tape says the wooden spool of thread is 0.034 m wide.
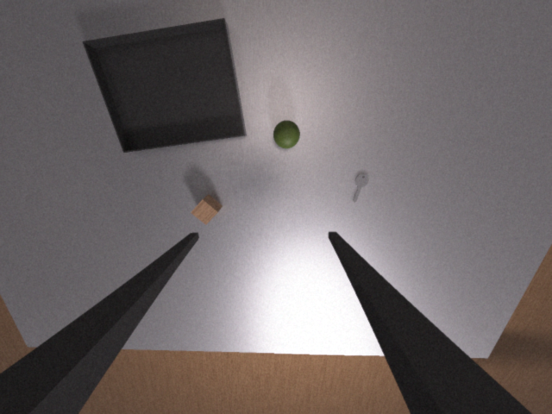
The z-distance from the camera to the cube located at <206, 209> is 0.327 m.
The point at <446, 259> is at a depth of 0.398 m.
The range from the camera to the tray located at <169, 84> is 0.294 m.
